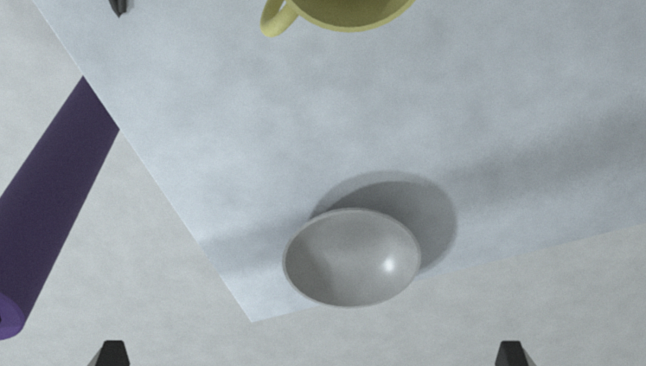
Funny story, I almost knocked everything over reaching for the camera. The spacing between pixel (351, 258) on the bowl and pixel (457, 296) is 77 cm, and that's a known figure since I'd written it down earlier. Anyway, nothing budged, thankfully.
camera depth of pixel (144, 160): 36.1 cm
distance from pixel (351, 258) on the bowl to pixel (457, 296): 77 cm
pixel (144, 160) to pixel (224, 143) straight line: 5.3 cm
